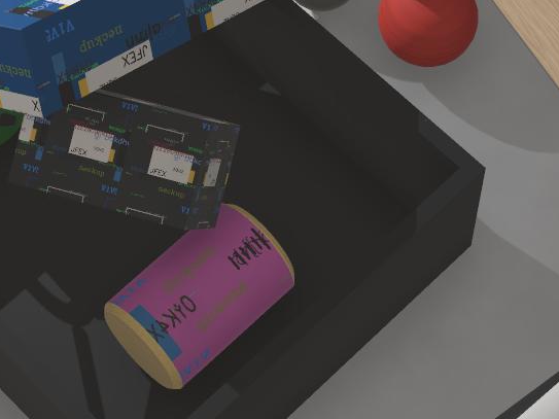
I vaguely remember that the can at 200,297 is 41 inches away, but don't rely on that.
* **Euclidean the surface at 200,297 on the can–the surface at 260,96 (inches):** 8
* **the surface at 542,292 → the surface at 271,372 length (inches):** 9.3
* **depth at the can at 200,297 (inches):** 49.1
